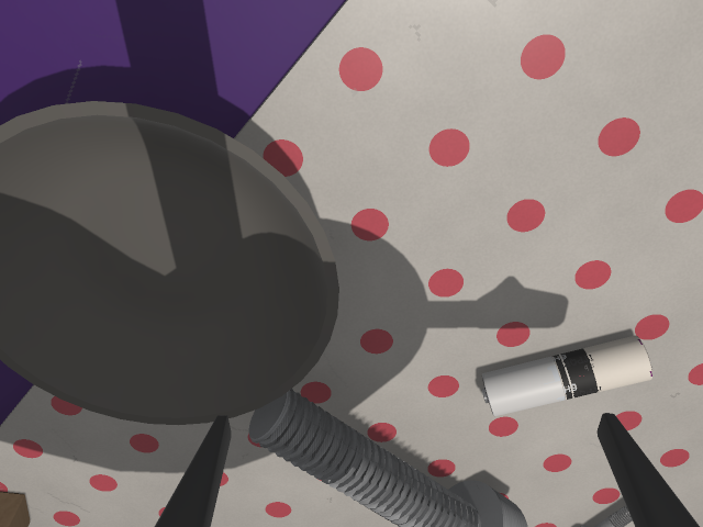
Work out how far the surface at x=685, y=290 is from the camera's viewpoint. Somewhere near 7.3 inches.
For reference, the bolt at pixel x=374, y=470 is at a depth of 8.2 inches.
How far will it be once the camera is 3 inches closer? That would be 5.2 inches.
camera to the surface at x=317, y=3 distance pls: Depth: 6 inches.
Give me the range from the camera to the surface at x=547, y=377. The depth is 8 inches.
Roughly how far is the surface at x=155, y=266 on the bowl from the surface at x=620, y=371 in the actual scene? Straight line: 6 inches.
